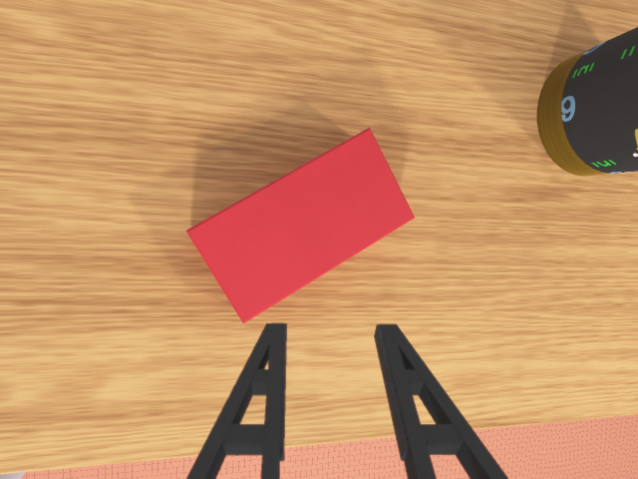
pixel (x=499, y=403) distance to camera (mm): 211
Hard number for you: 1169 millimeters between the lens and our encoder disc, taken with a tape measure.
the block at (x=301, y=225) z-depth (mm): 153
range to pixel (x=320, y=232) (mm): 155
